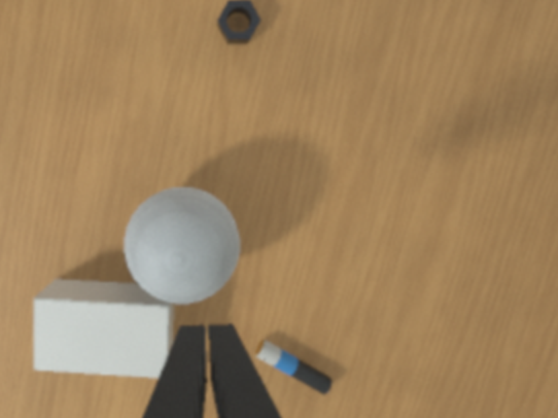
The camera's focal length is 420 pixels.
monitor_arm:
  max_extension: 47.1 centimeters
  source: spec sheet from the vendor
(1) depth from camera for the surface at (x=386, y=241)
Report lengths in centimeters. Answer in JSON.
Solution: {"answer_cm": 25.2}
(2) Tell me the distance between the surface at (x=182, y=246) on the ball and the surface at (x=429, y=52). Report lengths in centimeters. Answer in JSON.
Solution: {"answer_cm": 16.5}
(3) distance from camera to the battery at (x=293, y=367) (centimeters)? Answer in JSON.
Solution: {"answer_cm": 24.4}
